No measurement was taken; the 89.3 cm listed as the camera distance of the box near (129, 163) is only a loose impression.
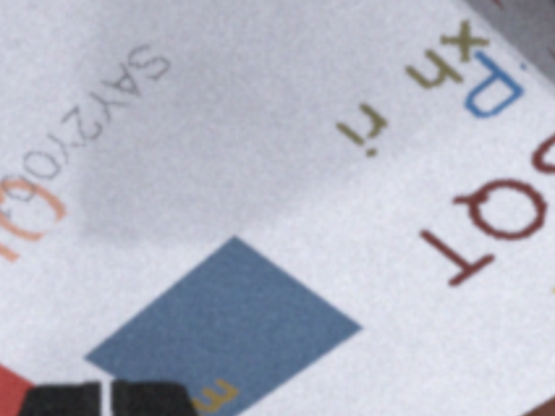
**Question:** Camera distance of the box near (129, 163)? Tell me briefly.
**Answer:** 13.3 cm or so.

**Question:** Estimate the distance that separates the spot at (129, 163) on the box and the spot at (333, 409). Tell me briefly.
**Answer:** I get 5 cm.

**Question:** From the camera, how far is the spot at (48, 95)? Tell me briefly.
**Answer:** 12.6 cm or so.

